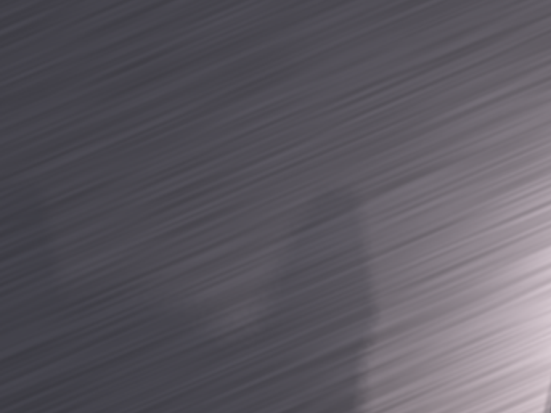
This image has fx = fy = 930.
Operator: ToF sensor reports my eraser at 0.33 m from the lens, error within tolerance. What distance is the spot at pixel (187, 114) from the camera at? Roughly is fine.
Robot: 0.25 m
